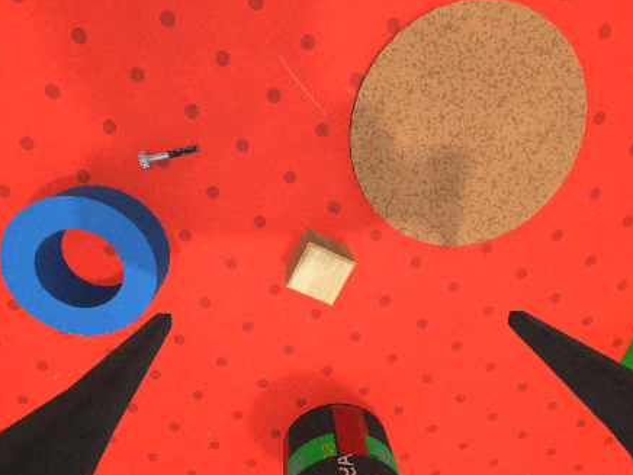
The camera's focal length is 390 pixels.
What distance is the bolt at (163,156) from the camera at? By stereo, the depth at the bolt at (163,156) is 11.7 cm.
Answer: 11.7 cm.
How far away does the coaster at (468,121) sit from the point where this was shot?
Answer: 12.4 cm.
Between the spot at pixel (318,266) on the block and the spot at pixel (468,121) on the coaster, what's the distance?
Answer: 6.6 cm.
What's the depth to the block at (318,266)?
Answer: 12.1 cm.
